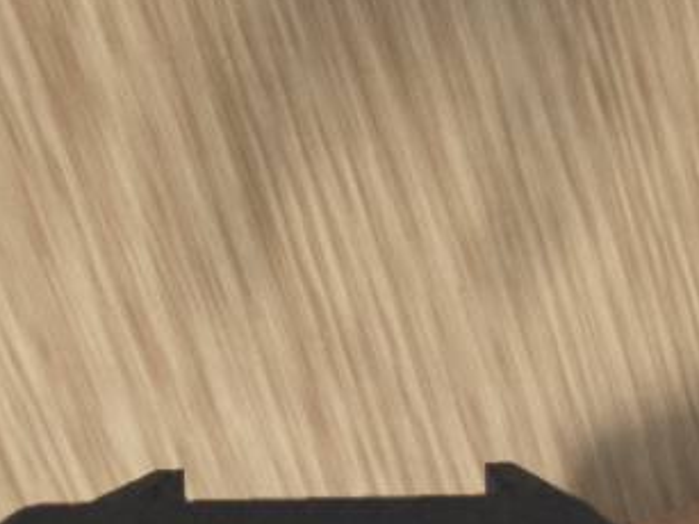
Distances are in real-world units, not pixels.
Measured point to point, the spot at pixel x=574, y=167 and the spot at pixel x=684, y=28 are 4.5cm apart.
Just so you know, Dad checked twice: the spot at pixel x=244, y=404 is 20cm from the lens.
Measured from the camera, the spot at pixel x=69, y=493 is 20.3cm away.
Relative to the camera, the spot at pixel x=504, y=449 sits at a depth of 19.7cm.
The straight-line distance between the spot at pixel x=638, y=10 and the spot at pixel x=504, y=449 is 12.6cm.
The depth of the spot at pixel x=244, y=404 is 20cm.
